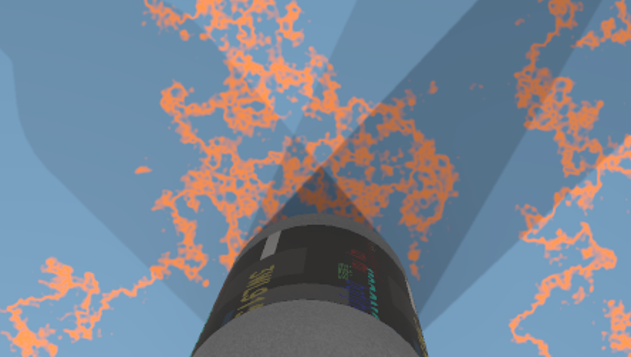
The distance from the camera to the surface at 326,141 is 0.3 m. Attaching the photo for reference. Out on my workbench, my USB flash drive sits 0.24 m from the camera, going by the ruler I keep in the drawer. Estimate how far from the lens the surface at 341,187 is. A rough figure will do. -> 0.3 m
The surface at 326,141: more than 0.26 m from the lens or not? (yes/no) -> yes
